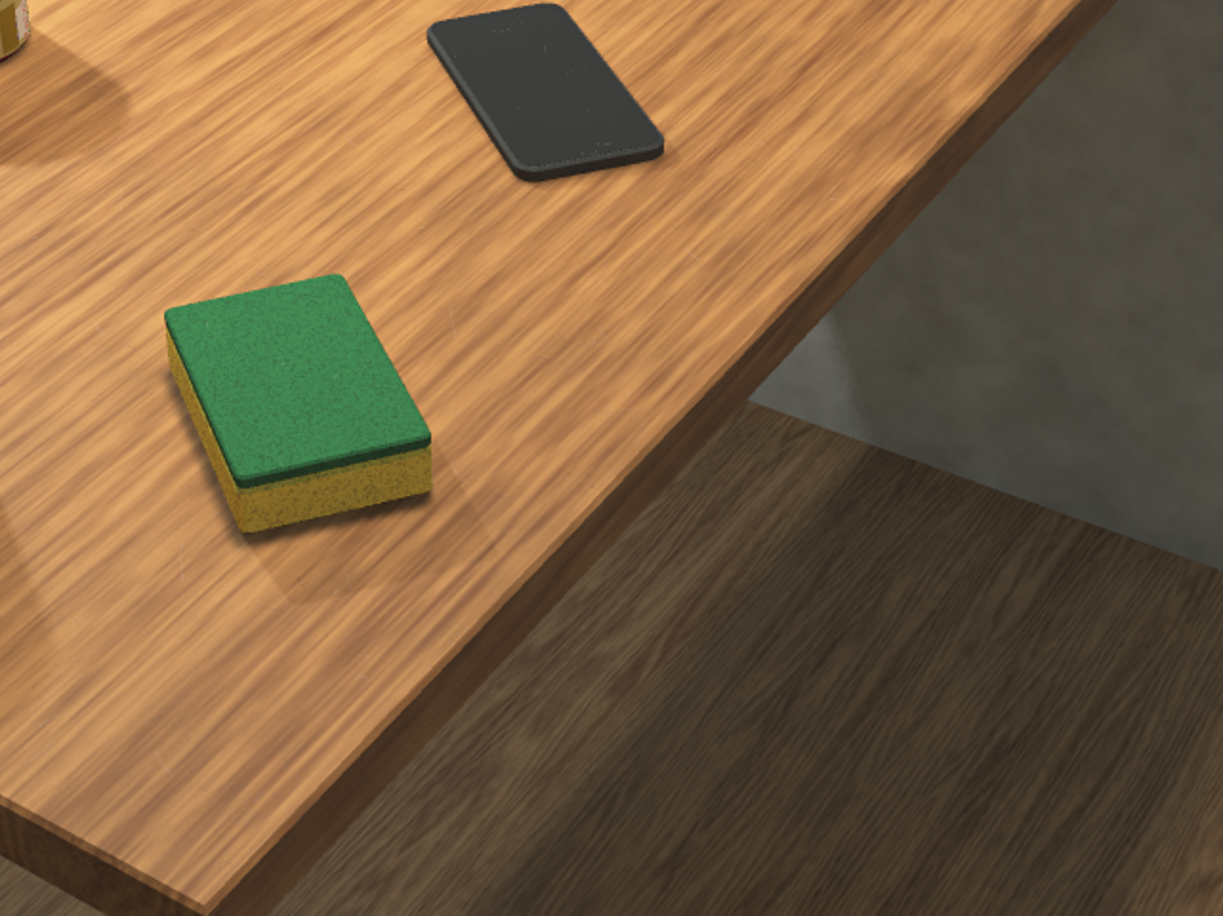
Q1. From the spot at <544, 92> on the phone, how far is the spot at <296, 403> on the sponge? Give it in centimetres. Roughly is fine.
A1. Roughly 28 cm

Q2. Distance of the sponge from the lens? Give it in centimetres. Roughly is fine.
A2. Roughly 92 cm

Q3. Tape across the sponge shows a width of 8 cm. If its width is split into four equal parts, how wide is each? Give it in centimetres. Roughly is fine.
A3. 2 cm

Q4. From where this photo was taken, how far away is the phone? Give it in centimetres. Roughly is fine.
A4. Roughly 117 cm

